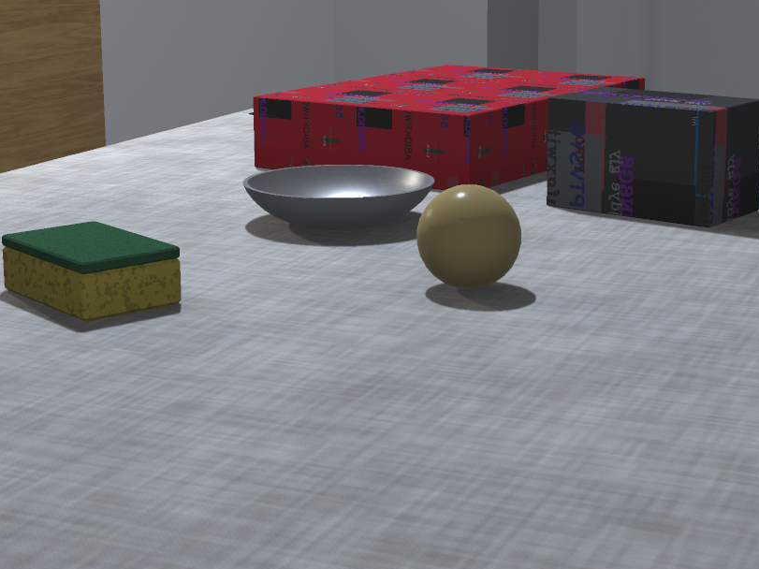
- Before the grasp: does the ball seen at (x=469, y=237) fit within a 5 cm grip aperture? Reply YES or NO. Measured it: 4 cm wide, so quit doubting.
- YES
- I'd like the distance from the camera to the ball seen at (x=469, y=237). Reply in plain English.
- The ball seen at (x=469, y=237) sits 60 cm from the camera.
